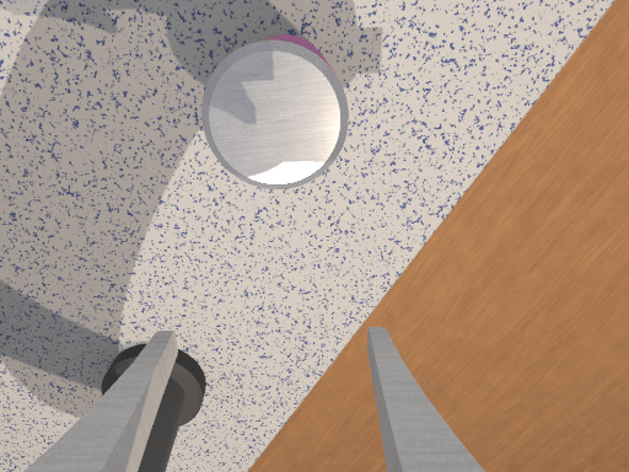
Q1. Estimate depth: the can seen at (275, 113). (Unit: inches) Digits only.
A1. 7.6

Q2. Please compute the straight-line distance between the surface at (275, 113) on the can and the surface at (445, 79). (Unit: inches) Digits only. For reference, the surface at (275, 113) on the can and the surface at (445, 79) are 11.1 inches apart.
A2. 11.1

